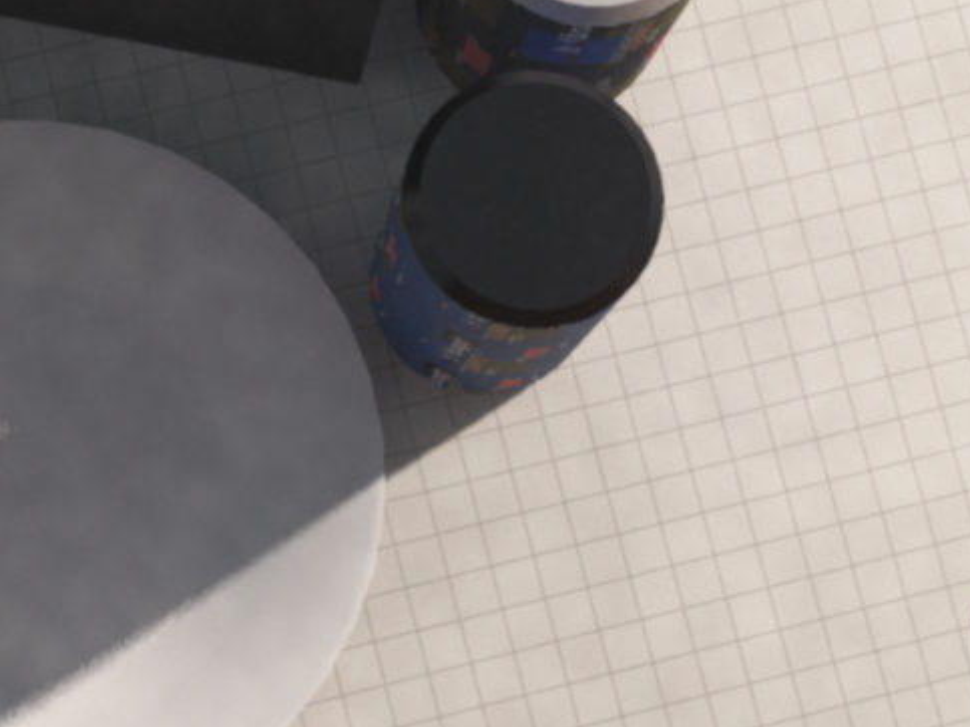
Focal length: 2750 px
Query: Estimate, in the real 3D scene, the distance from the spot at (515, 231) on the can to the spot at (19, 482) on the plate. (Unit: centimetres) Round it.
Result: 18 centimetres or so.
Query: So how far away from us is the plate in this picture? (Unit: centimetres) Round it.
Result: That's 79 centimetres.
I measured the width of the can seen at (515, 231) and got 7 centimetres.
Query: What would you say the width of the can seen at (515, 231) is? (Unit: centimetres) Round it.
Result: 7 centimetres, as you mentioned.
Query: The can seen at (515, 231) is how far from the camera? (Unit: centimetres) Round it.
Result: The depth is 75 centimetres.
